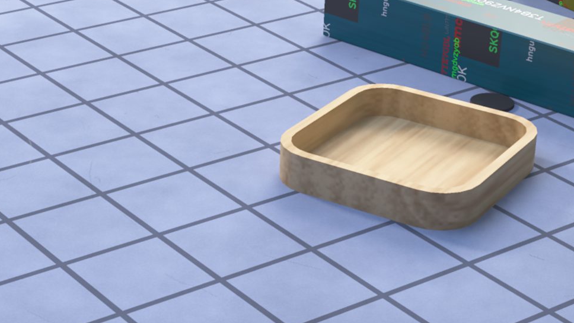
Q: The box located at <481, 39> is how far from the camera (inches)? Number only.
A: 33.9
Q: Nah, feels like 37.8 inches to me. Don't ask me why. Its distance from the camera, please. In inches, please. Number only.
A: 33.9
